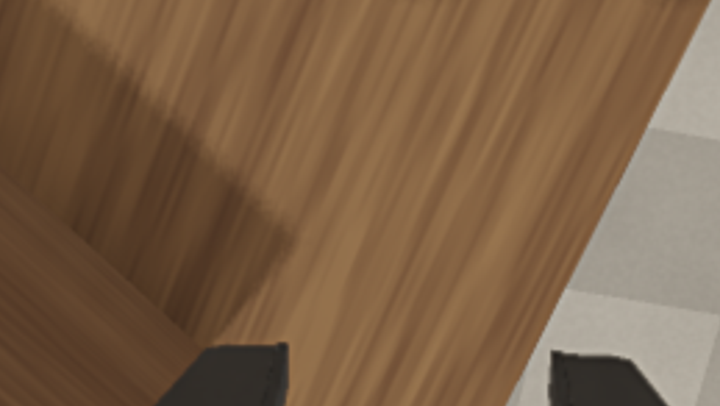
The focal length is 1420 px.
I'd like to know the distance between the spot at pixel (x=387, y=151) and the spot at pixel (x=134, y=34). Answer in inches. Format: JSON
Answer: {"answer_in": 1.2}
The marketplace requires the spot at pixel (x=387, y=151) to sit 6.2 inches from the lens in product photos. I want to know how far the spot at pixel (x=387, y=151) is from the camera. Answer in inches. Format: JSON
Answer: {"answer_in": 6.5}
